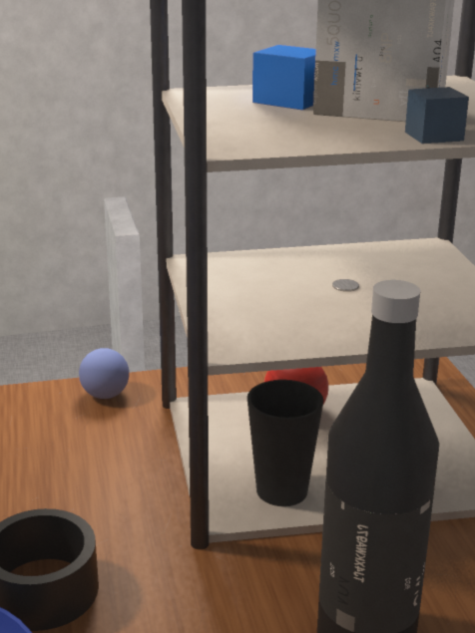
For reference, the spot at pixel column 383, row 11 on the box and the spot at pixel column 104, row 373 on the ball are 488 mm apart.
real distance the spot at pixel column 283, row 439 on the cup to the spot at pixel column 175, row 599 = 166 mm
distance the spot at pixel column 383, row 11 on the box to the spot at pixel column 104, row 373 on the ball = 488 mm
